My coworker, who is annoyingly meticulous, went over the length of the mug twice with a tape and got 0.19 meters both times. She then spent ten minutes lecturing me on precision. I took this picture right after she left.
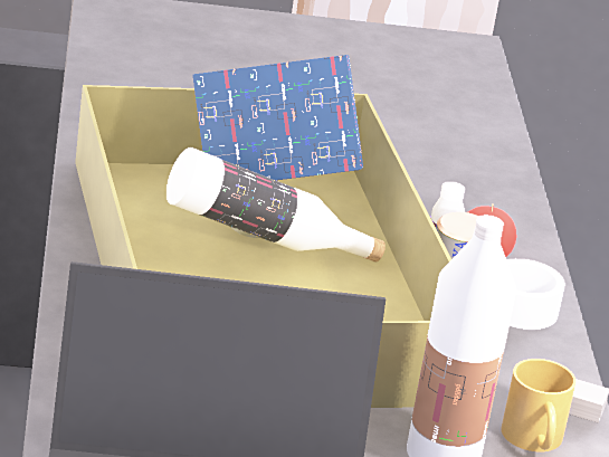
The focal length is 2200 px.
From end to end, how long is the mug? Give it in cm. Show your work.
Actual span ≈ 19.0 cm (as stated)
So the length is 19.0 cm.
